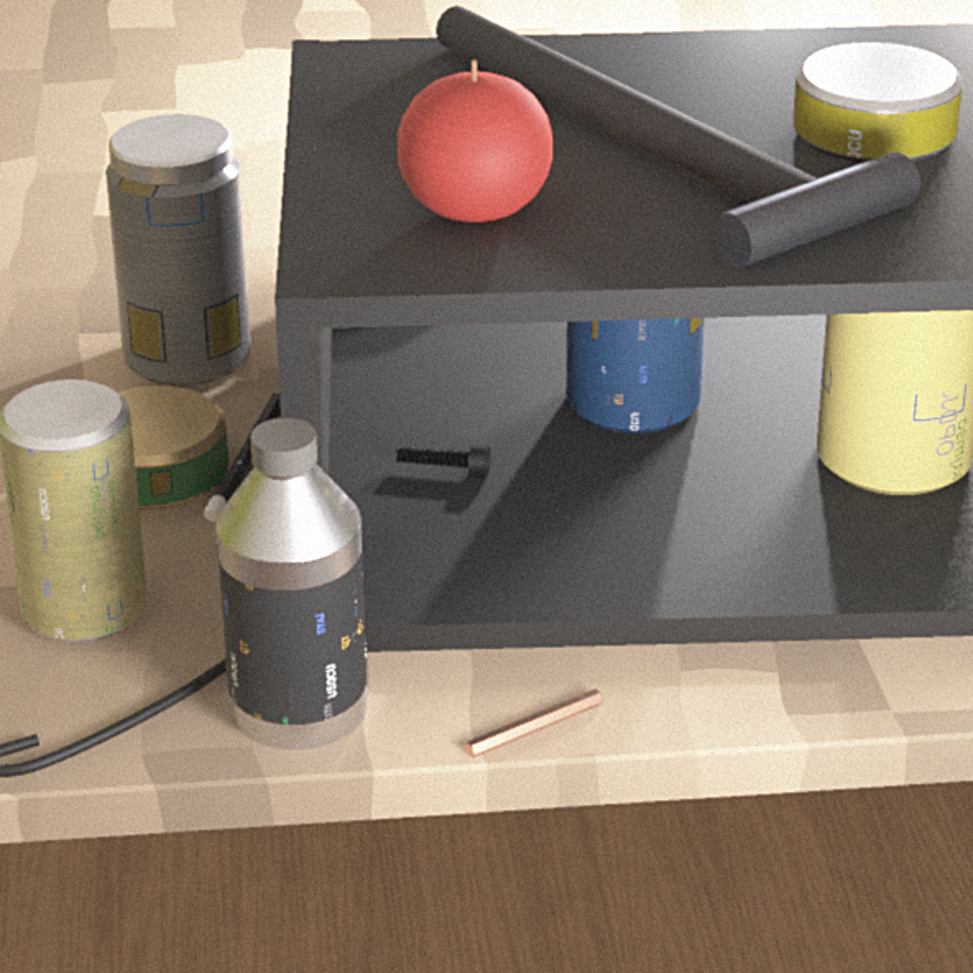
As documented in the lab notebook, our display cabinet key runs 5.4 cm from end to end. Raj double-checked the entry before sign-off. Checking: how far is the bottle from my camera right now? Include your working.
Physical size: about 16.3 cm
Opposite edges: (281, 419), (303, 747)
Apparent size = sqrt((303 - 281)^2 + (747 - 419)^2) = 329 px
Focal length: about 2380 px
Distance from the camera = focal length * physical size / apparent size = 2380 * 16.3 / 329 = 117.9 cm
